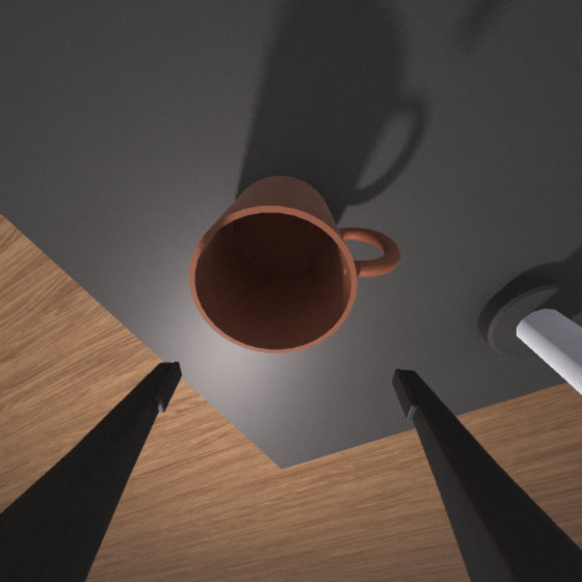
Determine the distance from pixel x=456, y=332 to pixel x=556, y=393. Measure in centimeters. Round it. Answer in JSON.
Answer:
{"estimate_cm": 150}
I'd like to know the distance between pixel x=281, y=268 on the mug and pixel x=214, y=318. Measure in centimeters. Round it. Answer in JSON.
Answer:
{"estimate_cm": 11}
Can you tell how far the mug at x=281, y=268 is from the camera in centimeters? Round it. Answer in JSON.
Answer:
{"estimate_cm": 25}
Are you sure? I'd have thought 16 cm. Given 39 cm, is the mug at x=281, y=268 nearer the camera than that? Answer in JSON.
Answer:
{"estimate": true}
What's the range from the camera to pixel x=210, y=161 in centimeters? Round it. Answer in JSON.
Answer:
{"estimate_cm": 21}
